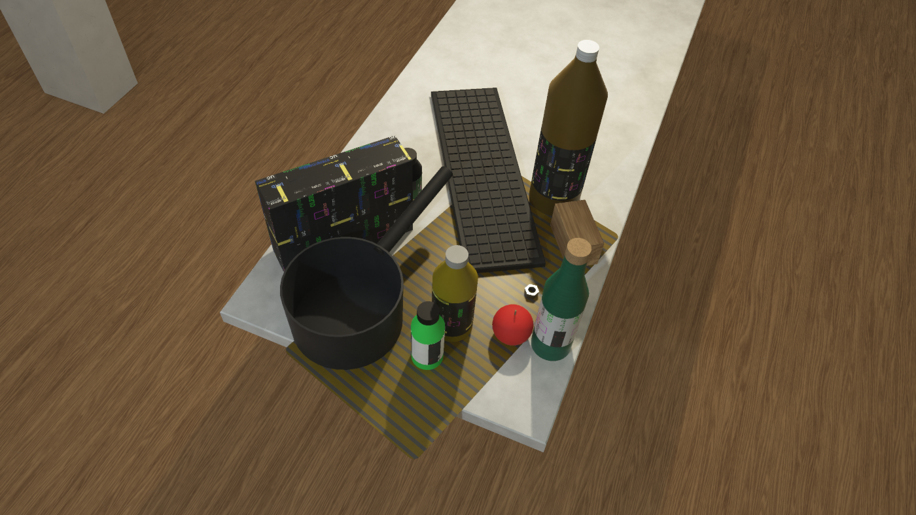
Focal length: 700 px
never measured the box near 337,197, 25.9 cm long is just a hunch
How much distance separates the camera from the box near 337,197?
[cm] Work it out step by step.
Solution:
True size ≈ 22.5 cm
Endpoints: (267, 227), (412, 180)
Apparent size = √((412 − 267)² + (227 − 180)²) = 152 px
Distance from the camera = focal length × true size / apparent size = 700 × 22.5 / 152 = 103.6 cm
